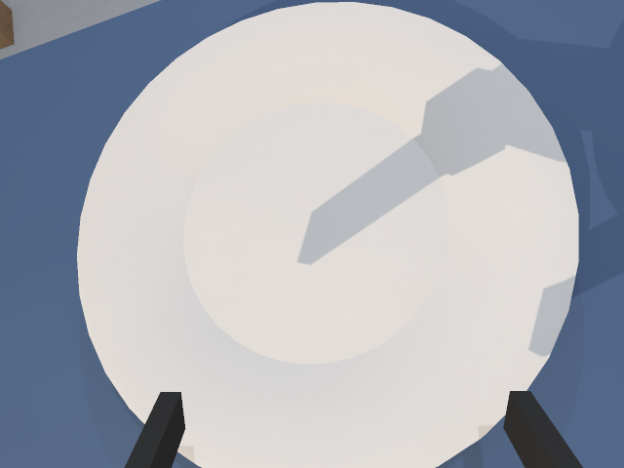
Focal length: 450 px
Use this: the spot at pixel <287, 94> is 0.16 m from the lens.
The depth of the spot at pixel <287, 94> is 0.16 m.
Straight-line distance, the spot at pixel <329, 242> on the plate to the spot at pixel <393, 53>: 0.07 m.
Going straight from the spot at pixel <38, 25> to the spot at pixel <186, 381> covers 1.33 m.
